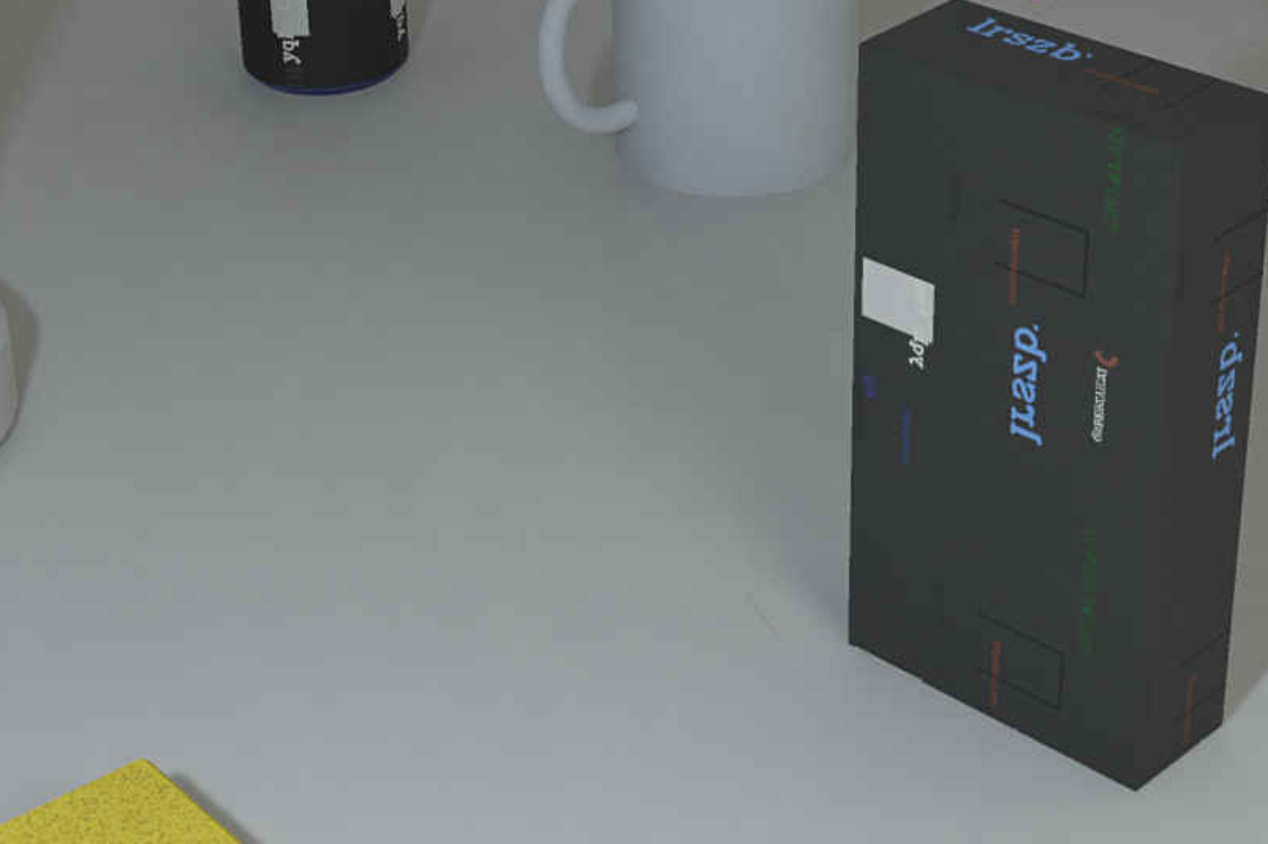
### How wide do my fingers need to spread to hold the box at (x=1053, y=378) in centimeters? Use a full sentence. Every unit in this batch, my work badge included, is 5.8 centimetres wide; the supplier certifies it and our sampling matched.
The box at (x=1053, y=378) has a width of 9.9 centimetres.

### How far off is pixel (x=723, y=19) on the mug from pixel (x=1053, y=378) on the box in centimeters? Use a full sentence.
Taking depth into account, pixel (x=1053, y=378) on the box and pixel (x=723, y=19) on the mug are 32.5 centimetres apart.

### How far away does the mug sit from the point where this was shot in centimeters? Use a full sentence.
The depth of the mug is 99.7 centimetres.

